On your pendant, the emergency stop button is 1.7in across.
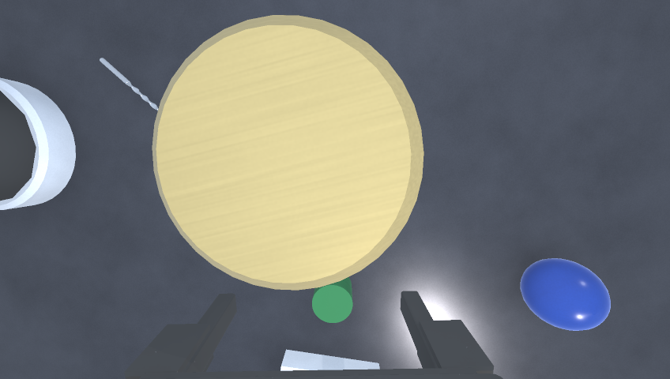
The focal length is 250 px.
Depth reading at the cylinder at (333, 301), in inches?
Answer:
About 6.5in.
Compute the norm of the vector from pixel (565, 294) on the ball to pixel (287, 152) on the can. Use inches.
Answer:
About 7.2in.
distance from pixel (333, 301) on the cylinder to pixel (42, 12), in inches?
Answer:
About 10.9in.
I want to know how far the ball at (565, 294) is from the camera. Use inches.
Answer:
About 5.8in.
